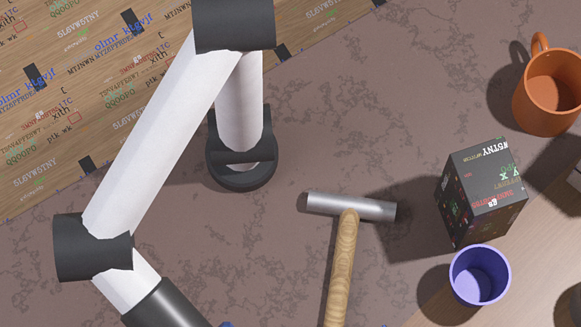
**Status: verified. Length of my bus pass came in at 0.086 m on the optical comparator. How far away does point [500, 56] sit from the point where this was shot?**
2.09 m.

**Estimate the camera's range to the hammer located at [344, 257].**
1.99 m.

